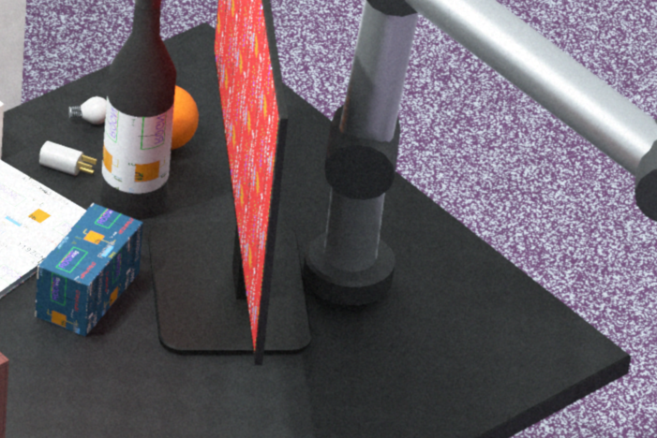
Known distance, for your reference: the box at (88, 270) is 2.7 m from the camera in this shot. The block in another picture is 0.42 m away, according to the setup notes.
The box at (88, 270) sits 2.7 m from the camera.
